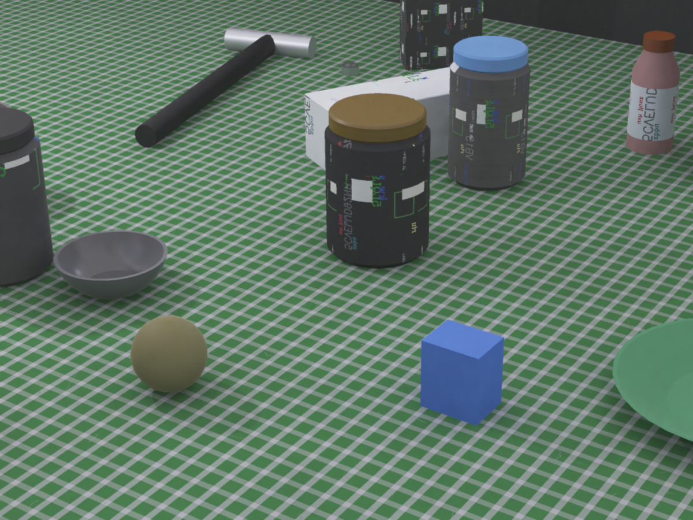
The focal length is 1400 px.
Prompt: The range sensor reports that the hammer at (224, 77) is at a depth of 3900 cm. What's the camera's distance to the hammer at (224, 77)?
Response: 3900 cm can't be right. It looks like about 155.9 cm.

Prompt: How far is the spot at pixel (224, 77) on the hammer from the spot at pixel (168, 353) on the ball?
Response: About 64 cm

